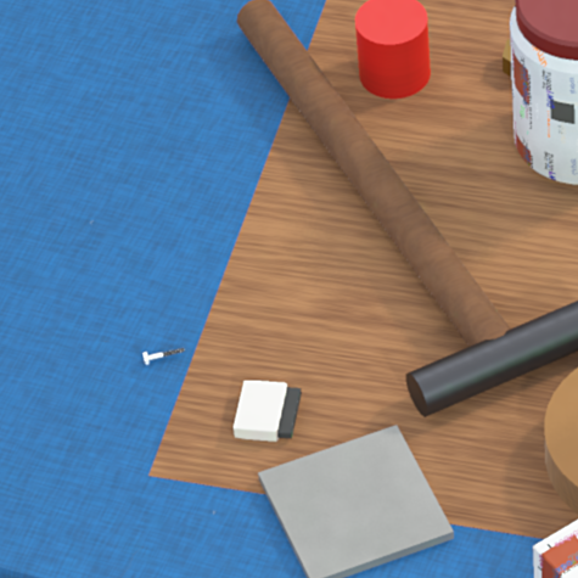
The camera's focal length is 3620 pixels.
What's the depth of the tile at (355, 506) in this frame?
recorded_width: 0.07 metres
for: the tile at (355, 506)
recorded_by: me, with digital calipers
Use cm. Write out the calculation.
Real size = 7.0 cm (as stated)
Endpoints: (284, 531), (426, 480)
Size in the image = √((426 − 284)² + (531 − 480)²) = 151 px
Distance from the camera = focal length × real size / size in the image = 3620 × 7.0 / 151 = 167.8 cm
